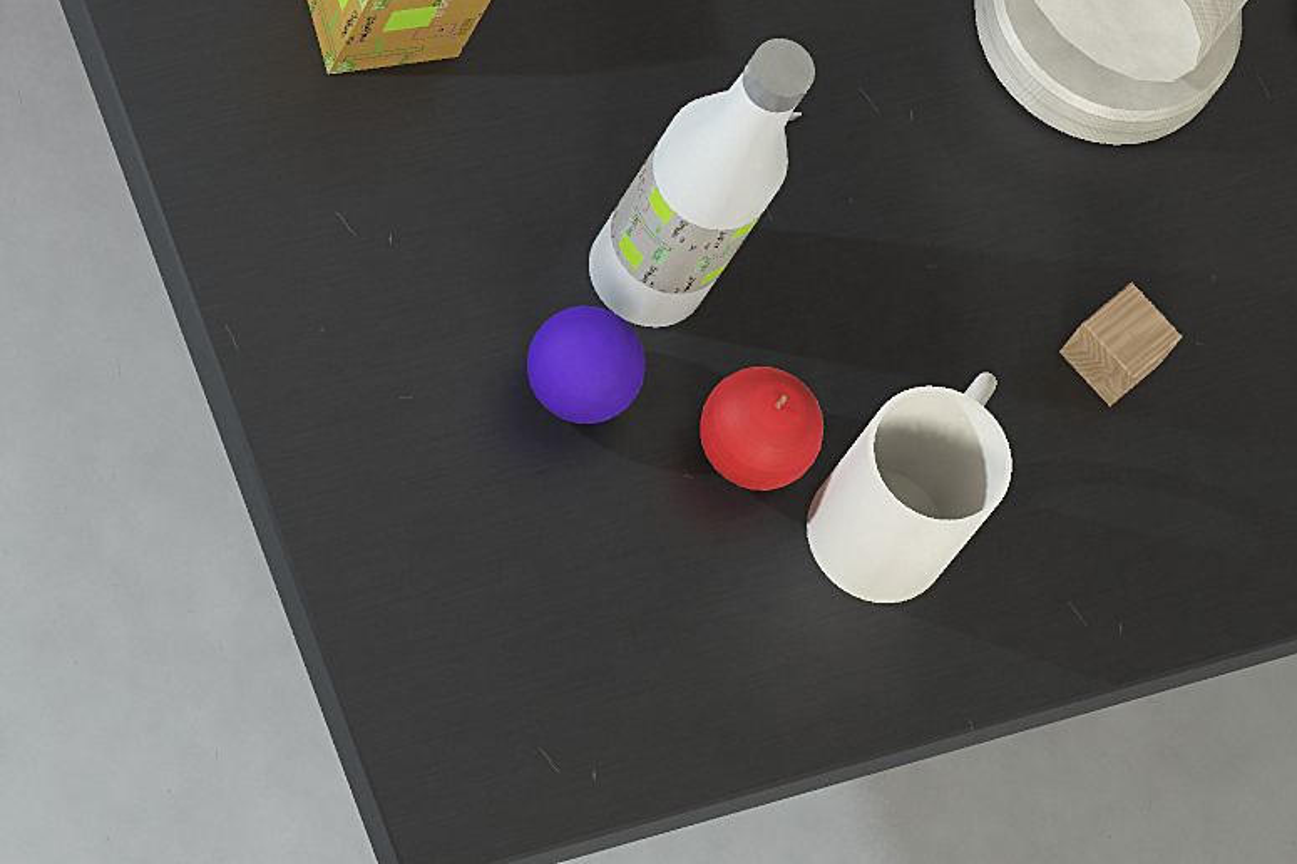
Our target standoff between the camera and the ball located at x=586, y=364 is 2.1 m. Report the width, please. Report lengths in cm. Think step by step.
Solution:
Distance ≈ 347.4 cm
Edges: (528, 365), (645, 365)
Span in pixels = 645 - 528 = 117 px
Focal length ≈ 7270 px
True span = distance * span in pixels / focal length = 347.4 * 117 / 7270 = 5.6 cm
